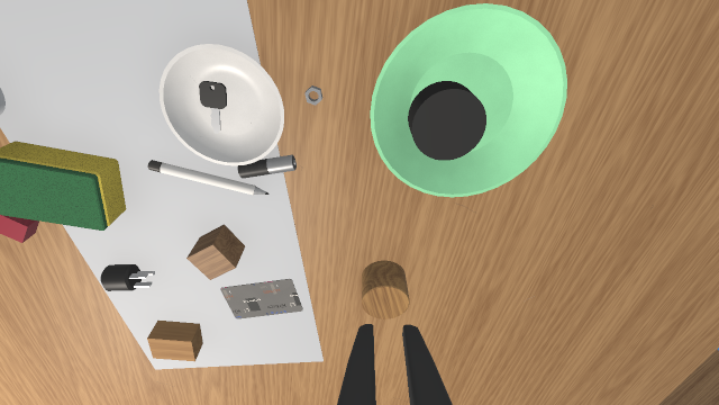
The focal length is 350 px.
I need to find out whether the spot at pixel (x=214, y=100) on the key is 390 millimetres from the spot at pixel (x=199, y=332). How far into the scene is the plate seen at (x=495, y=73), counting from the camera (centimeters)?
Approx. 27.7 cm

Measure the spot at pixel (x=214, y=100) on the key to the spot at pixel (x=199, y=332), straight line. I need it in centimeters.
Approx. 30.2 cm

